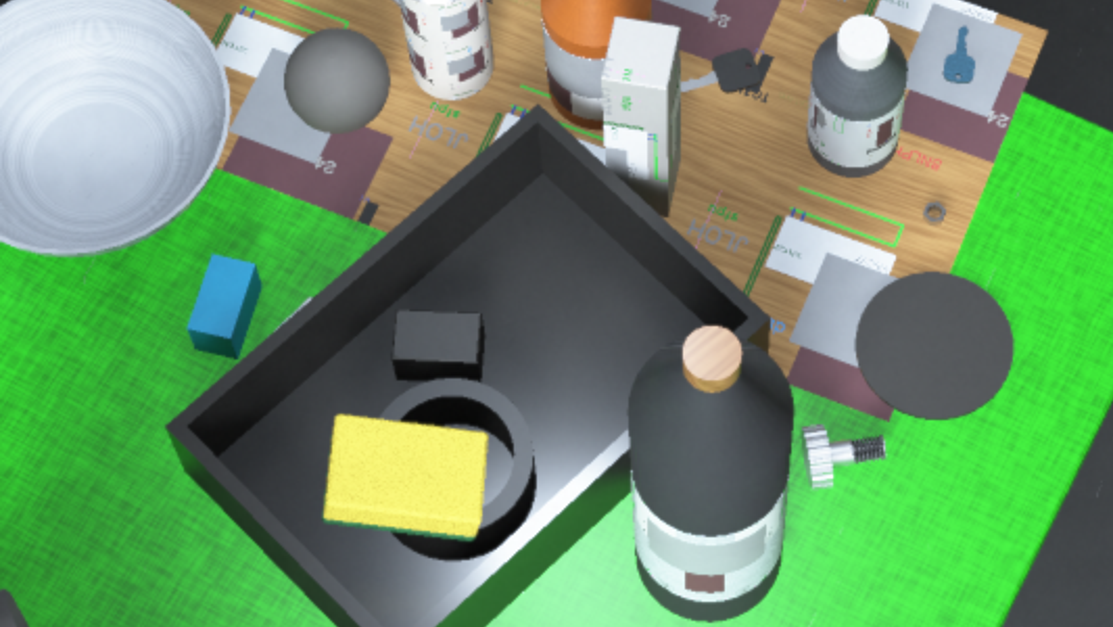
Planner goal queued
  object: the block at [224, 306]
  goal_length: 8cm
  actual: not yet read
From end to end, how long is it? Approximately 6cm
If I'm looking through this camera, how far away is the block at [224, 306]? Approximately 184cm
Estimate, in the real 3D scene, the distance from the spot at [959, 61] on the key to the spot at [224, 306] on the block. Approximately 49cm
